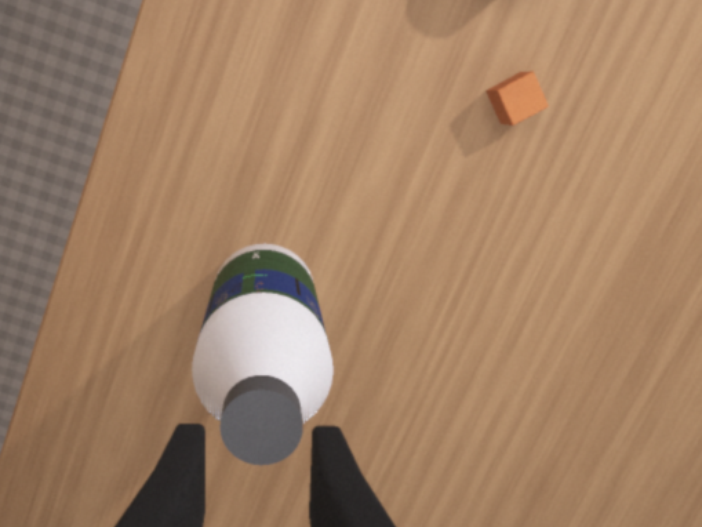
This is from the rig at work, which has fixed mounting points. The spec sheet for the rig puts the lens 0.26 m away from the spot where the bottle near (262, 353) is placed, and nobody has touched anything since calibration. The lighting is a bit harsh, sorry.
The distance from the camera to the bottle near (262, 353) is 0.26 m.
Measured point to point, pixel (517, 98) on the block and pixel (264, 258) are 0.157 m apart.
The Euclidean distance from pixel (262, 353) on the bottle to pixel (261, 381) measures 0.02 m.
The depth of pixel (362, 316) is 0.409 m.
